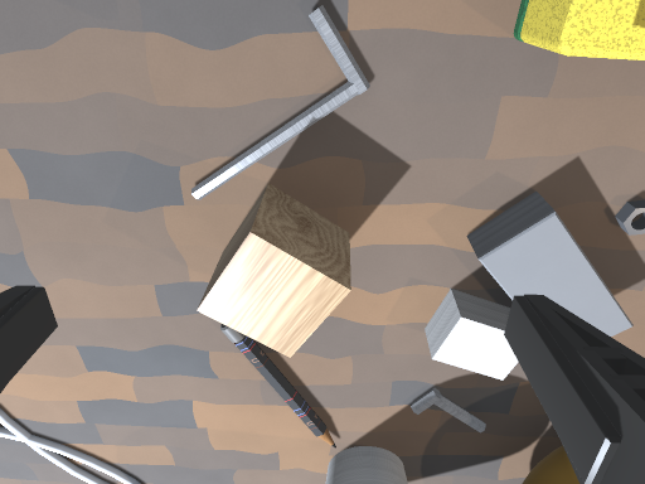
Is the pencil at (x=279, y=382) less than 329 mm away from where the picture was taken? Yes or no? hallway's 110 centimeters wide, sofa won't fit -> yes
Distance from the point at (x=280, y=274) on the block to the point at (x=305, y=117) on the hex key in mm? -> 60
